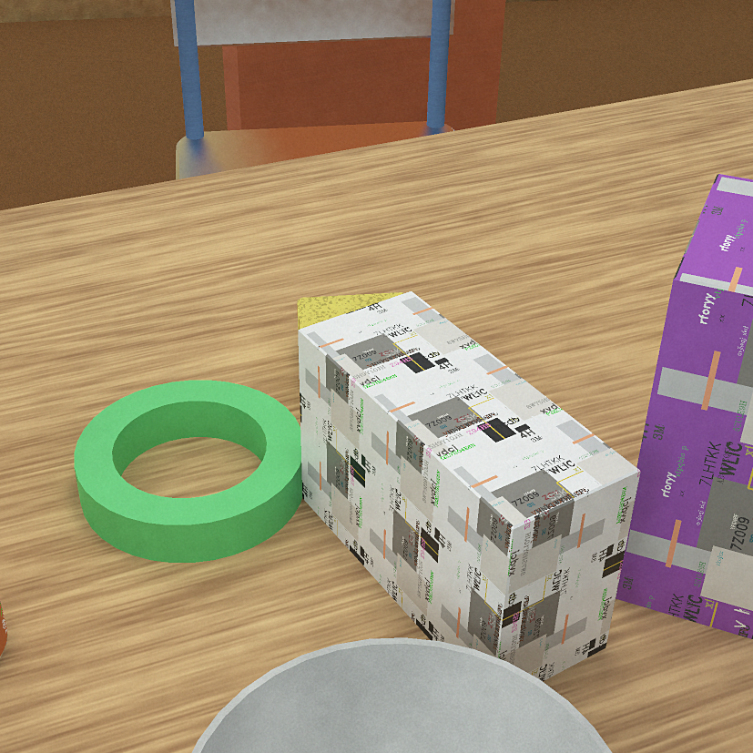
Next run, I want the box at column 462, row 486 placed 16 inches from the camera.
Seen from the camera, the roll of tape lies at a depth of 21.6 inches.
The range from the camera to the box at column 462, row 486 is 17.7 inches.
